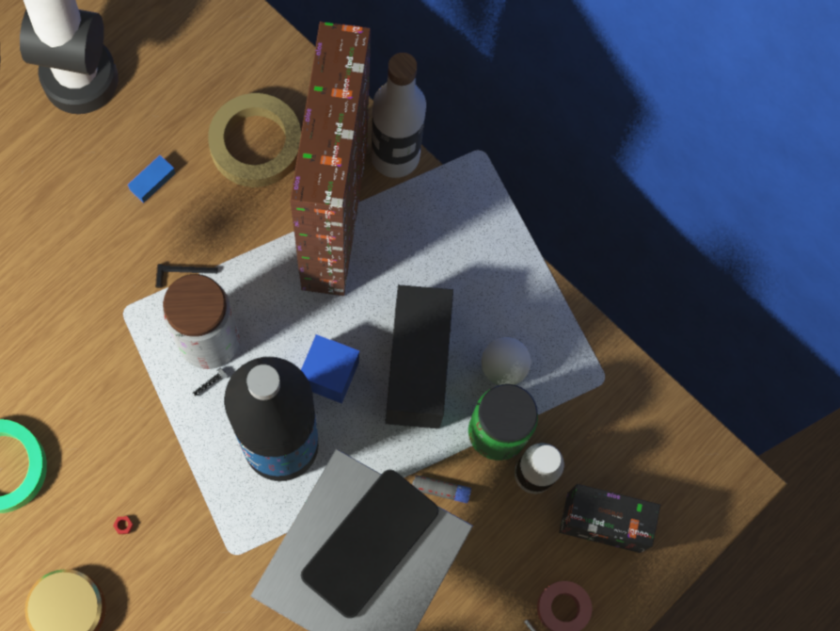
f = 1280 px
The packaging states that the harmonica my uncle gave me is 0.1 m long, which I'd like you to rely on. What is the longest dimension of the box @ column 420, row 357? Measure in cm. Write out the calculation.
Depth: about 145.2 cm
Opposite edges: (413, 425), (426, 287)
Size in the image = sqrt((426 - 413)^2 + (425 - 287)^2) = 139 px
Real size = depth * size in the image / focal length = 145.2 * 139 / 1280 = 15.8 cm
